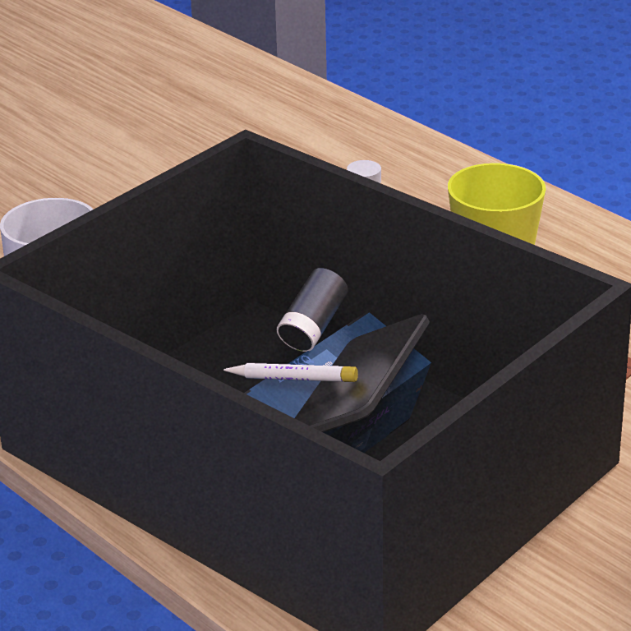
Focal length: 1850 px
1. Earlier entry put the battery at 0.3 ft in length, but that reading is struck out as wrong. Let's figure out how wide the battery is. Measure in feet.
0.1 ft
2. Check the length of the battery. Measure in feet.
0.2 ft
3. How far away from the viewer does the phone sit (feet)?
4.5 ft
